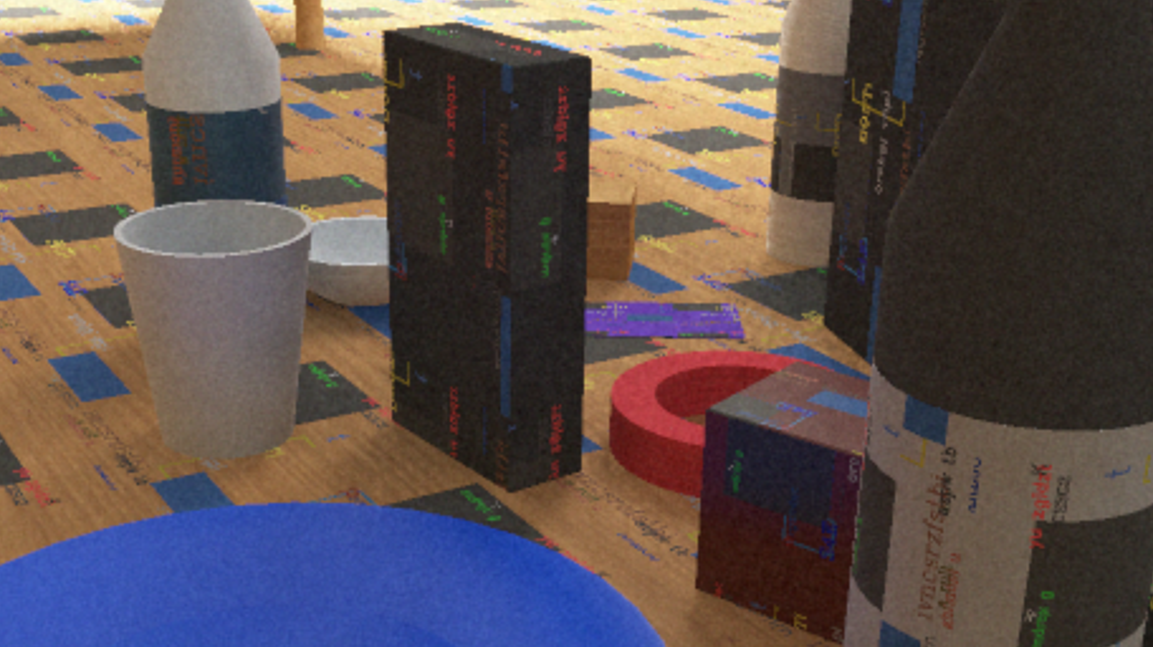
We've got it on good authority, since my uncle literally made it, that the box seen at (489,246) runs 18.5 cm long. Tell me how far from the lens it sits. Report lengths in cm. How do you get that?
Physical size = 18.5 cm (your figure)
Edges: (486, 31), (486, 478)
Size in the image = 478 - 31 = 447 px
Focal length ≈ 1610 px
Distance = focal length × physical size / size in the image = 1610 × 18.5 / 447 = 66.6 cm
